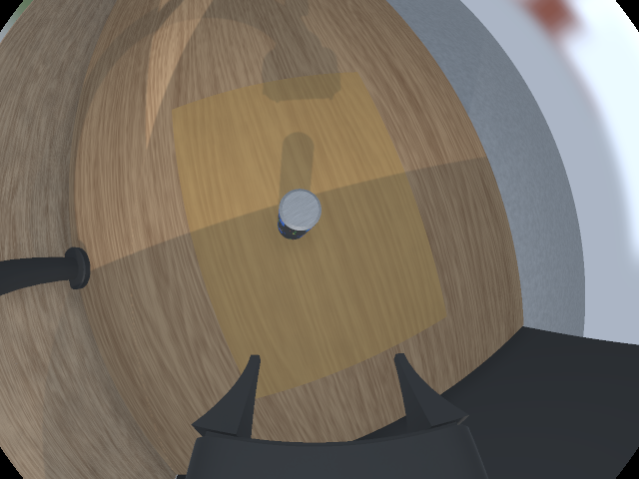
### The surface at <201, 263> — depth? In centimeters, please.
About 38 cm

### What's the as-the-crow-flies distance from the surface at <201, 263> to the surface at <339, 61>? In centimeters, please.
About 56.1 cm

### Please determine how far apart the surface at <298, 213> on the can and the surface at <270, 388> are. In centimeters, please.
About 33.5 cm

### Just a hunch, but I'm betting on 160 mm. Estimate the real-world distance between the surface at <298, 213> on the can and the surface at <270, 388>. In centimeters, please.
About 33.5 cm

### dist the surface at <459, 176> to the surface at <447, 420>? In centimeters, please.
About 57.8 cm

